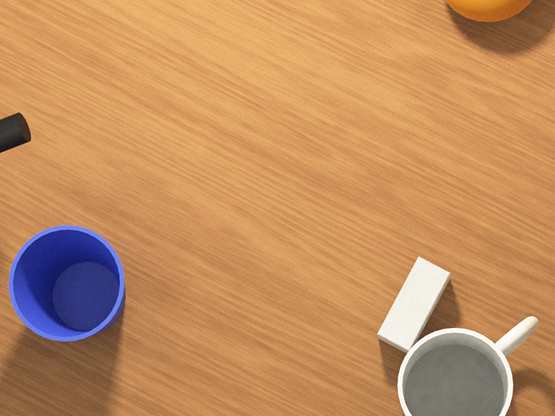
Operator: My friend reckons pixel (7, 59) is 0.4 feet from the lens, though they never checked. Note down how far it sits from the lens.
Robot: Around 5.7 feet.
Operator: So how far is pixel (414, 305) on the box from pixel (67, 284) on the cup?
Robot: Looks like 0.8 feet.
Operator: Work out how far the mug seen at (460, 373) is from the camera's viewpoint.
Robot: The mug seen at (460, 373) sits about 5.5 feet away.
